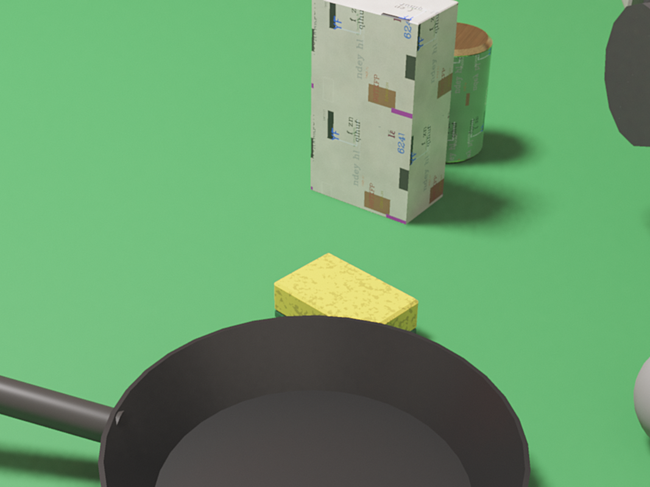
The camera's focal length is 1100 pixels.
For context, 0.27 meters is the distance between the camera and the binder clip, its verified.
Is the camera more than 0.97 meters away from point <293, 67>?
Yes.
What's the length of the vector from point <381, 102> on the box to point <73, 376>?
0.32 meters.
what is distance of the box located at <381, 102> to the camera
0.864 meters.
